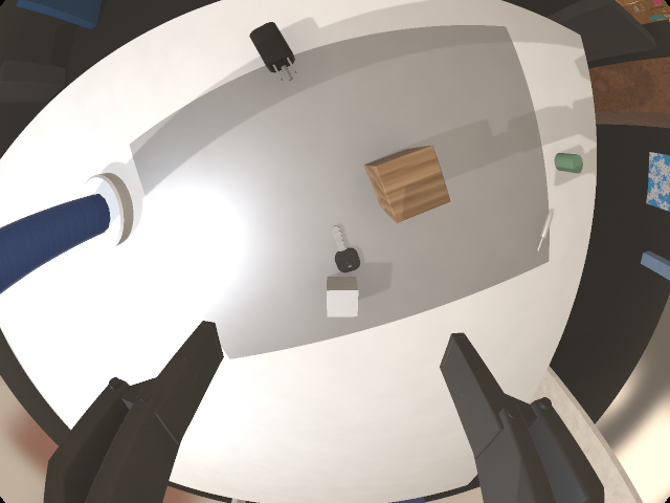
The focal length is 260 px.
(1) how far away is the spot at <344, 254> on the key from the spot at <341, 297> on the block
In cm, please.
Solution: 4.1
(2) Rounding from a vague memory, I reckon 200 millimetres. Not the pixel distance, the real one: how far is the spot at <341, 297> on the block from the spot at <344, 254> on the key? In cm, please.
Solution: 4.1
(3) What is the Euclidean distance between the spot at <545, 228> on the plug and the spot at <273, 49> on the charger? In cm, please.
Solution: 33.1
